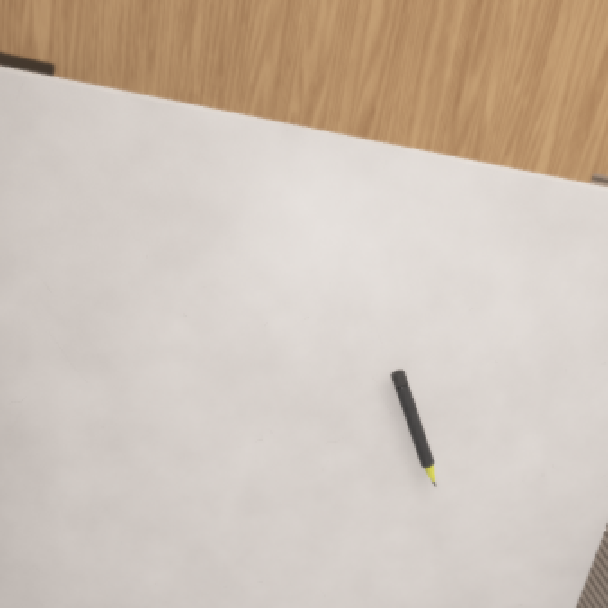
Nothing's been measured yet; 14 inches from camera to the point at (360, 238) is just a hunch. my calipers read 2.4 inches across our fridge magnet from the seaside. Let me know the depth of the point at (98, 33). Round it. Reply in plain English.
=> I'd say 48 inches.
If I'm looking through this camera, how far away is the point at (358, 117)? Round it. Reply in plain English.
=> 50 inches.
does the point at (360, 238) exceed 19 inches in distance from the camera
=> no
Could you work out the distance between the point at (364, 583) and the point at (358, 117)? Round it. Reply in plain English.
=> It's about 38 inches.
